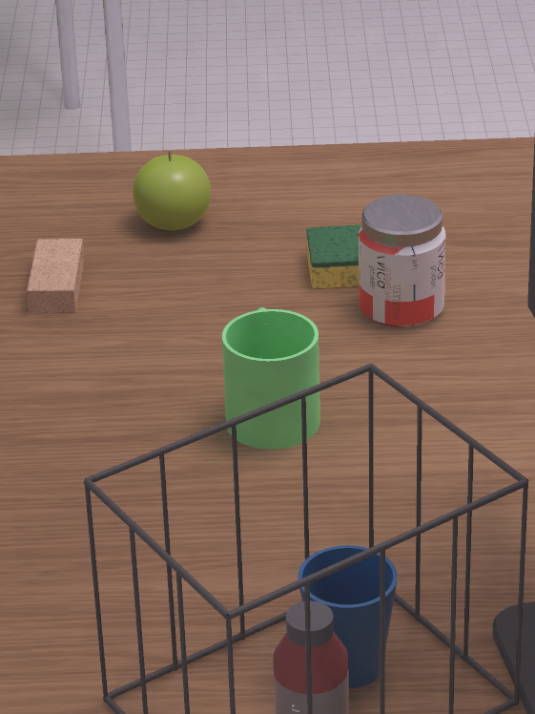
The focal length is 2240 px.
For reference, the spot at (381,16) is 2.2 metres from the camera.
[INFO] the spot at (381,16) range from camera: 2.2 metres.
